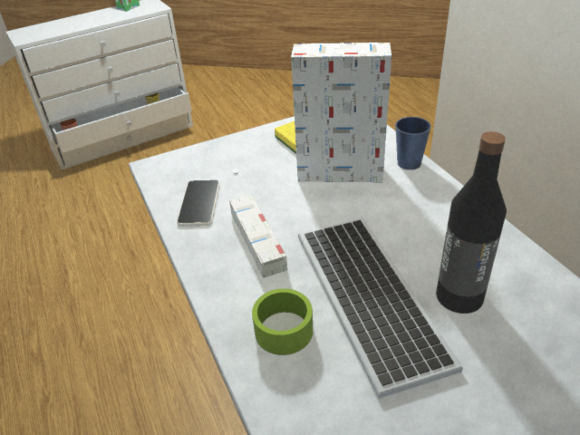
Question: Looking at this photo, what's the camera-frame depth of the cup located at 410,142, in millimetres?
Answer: 1134

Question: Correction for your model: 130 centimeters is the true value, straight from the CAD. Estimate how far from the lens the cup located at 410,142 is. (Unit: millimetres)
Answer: 1300

